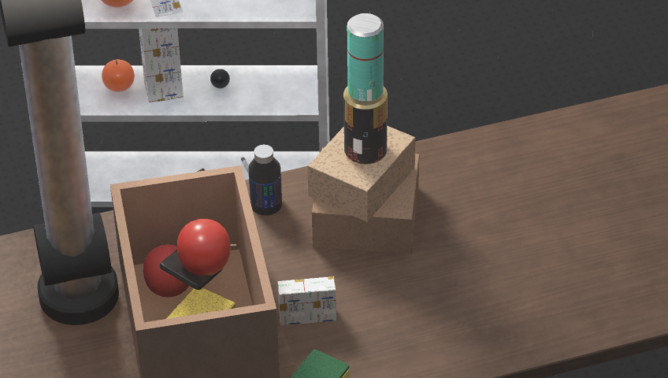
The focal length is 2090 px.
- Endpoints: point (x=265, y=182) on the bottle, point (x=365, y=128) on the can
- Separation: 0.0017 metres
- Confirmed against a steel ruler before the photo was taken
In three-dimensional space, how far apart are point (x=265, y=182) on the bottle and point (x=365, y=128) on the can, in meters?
That 0.0017 metres doesn't fit this picture. I'd estimate 0.22 metres.

